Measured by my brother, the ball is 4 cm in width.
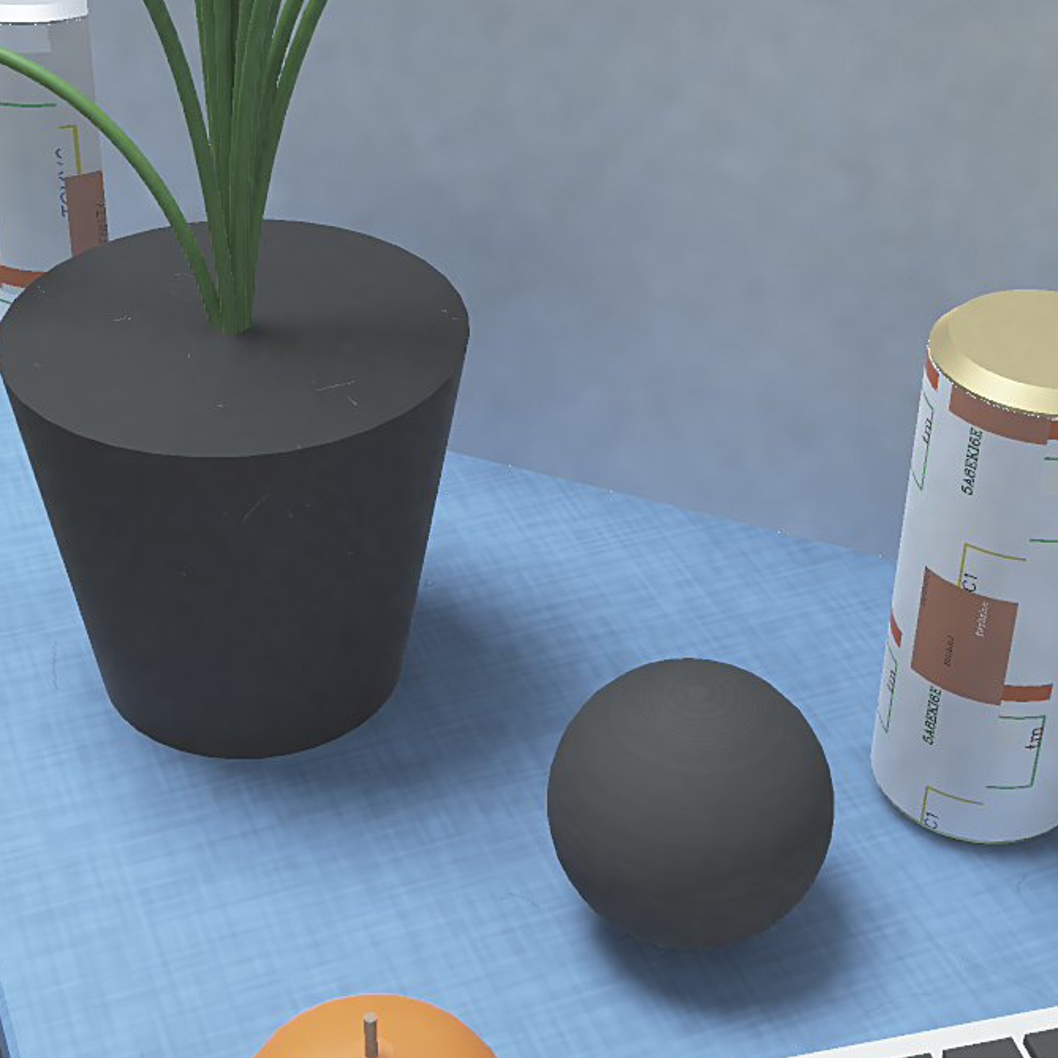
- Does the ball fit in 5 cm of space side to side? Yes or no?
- yes
